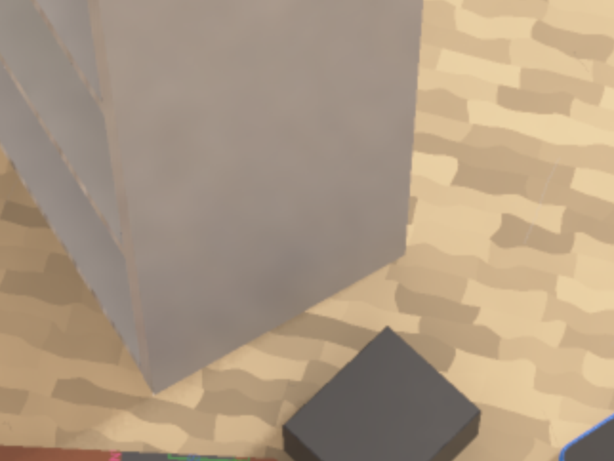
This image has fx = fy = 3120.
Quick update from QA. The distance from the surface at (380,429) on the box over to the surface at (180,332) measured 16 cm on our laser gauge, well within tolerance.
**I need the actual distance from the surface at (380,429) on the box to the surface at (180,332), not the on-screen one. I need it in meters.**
0.16 m.

